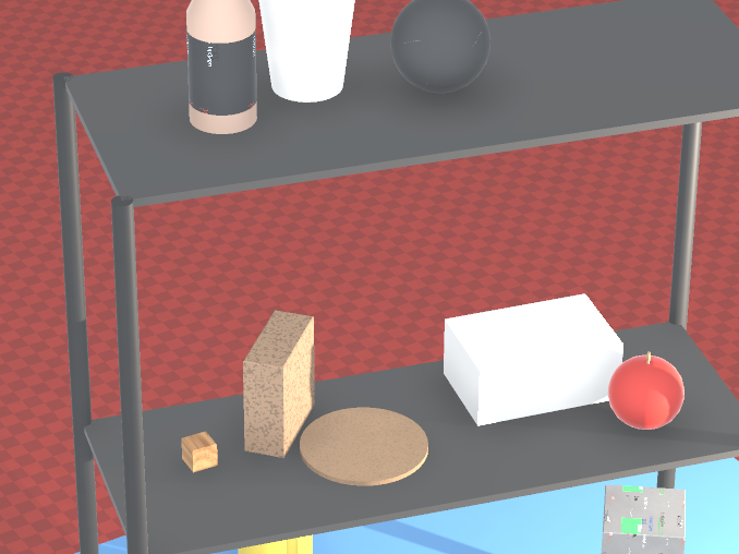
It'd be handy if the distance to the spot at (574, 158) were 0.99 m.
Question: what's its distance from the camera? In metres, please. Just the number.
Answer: 5.08

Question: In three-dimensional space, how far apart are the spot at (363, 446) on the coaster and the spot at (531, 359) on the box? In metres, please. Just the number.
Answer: 0.15

